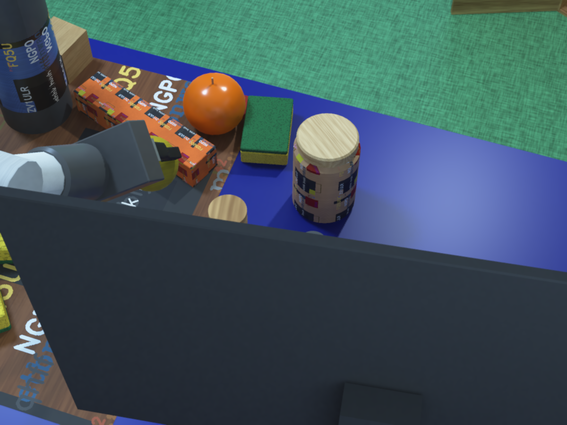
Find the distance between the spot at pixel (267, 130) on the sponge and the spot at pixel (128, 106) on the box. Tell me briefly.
Around 174 millimetres.
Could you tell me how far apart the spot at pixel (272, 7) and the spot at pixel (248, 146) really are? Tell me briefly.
The distance is about 1530 millimetres.
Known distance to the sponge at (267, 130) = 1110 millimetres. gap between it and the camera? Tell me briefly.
You said it's 1110 millimetres.
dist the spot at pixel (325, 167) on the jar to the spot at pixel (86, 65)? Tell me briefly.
Straight line: 408 millimetres.
